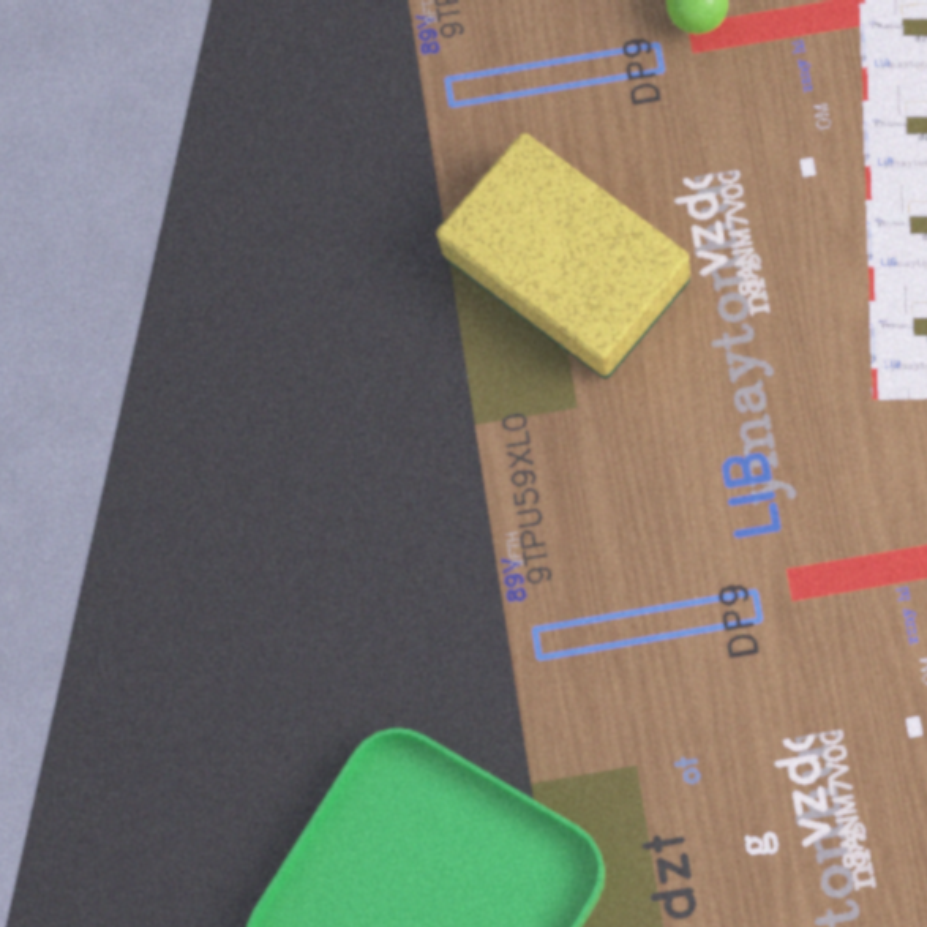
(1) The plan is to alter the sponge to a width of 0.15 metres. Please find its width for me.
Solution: approx. 0.08 metres
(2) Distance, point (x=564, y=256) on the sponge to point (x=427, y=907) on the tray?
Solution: approx. 0.34 metres
